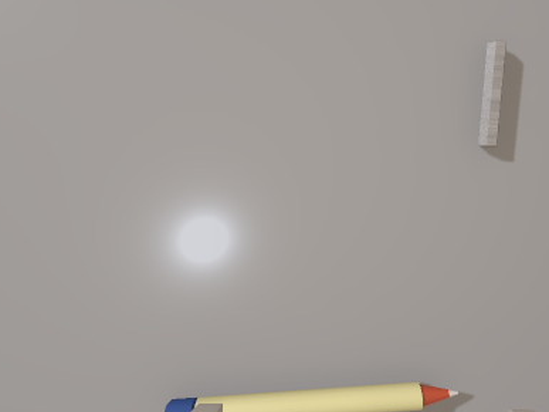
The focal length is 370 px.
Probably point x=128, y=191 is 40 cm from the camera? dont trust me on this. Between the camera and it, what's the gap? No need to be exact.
13 cm.
